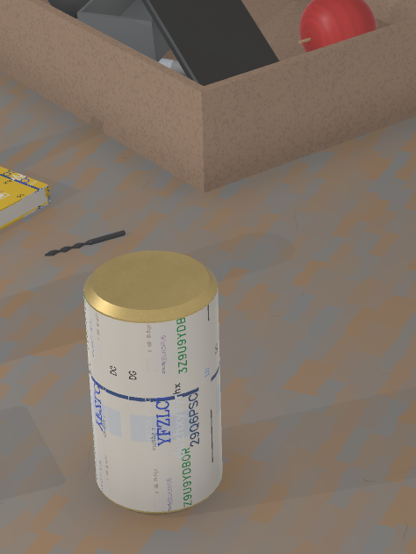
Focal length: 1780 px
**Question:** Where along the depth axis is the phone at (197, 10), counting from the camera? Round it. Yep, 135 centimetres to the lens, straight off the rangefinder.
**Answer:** 135 centimetres.

